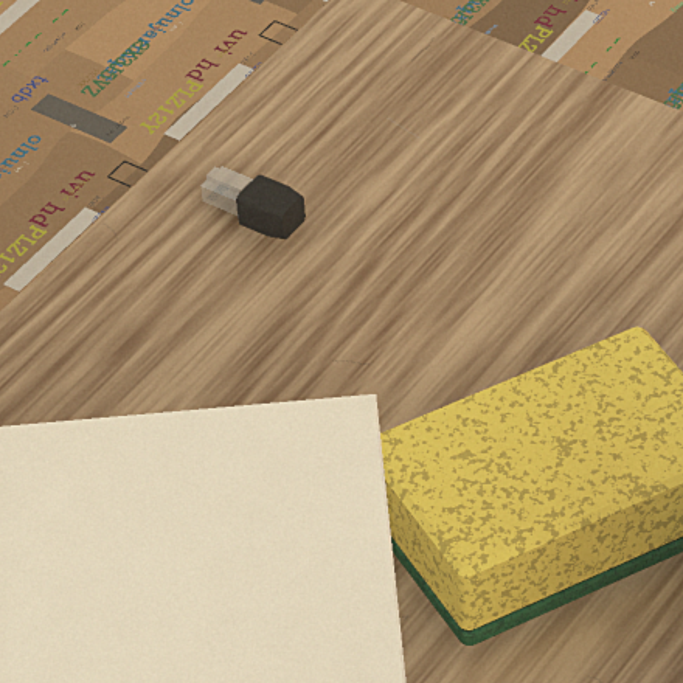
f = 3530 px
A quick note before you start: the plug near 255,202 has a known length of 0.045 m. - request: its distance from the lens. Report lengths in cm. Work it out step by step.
True size = 4.5 cm (given)
Endpoints: (207, 180), (302, 221)
Size in pixels = √((302 − 207)² + (221 − 180)²) = 103 px
Depth = focal length × true size / size in pixels = 3530 × 4.5 / 103 = 154.2 cm
